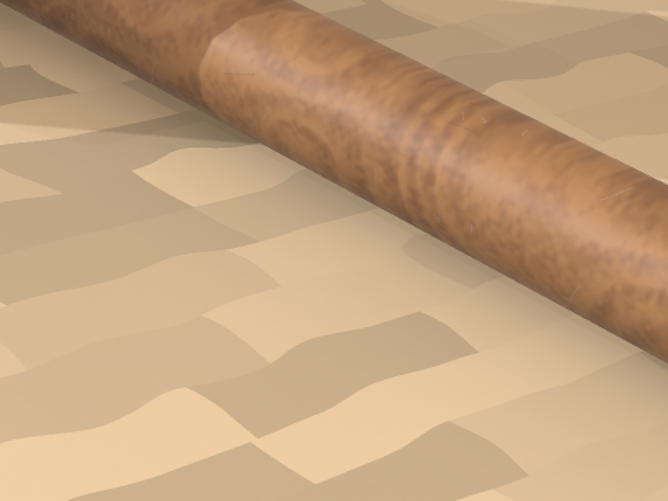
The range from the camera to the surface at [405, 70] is 35.7 centimeters.
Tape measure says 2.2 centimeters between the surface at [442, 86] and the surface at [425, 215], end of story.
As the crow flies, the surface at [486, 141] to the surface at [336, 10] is 12 centimeters.
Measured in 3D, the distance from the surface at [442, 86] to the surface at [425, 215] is 2.2 centimeters.
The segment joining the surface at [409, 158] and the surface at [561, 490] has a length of 7.4 centimeters.
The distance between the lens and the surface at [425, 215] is 35.6 centimeters.
